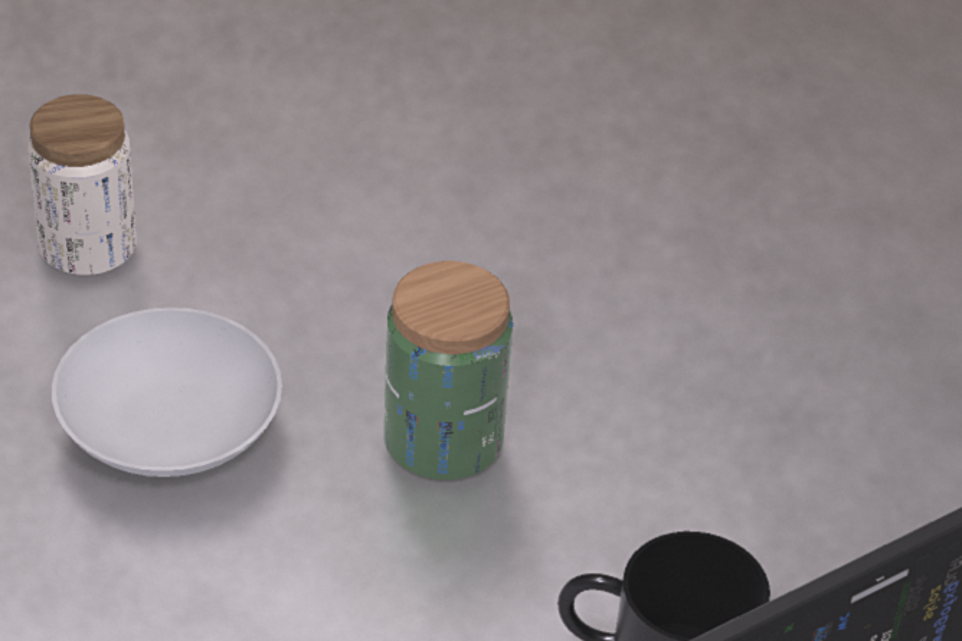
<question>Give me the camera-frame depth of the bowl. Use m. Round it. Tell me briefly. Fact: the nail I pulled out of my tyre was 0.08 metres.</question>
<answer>Estimated at 1.6 metres.</answer>
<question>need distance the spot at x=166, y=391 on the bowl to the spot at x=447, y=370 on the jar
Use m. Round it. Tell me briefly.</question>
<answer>About 0.2 metres apart.</answer>
